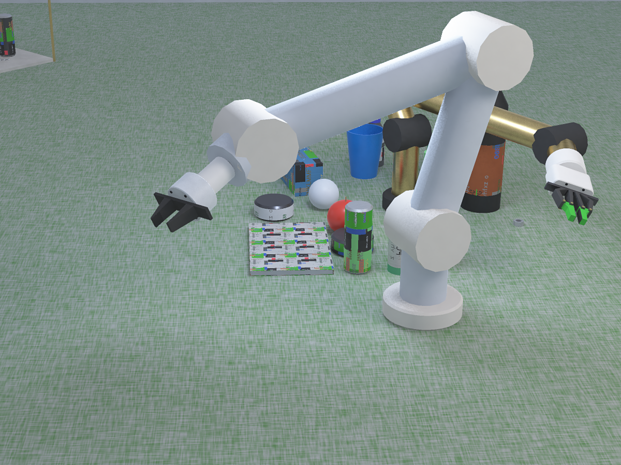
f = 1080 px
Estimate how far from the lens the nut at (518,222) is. 2.29 m
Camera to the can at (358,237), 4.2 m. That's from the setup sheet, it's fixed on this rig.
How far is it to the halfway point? 2.1 m
